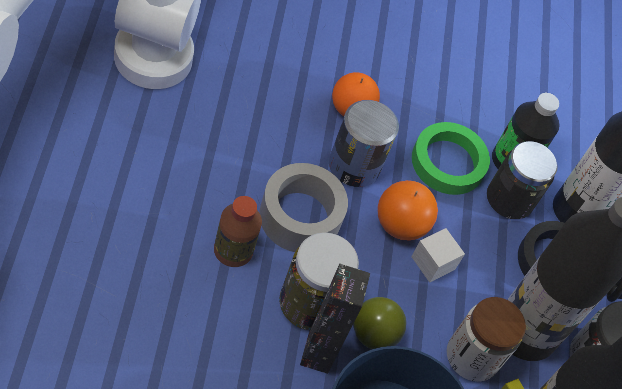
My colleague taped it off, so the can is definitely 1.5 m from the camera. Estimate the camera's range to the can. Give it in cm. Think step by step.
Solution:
Distance ≈ 150.0 cm (from the question)
No estimate is needed, so the answer is 150.0 cm.
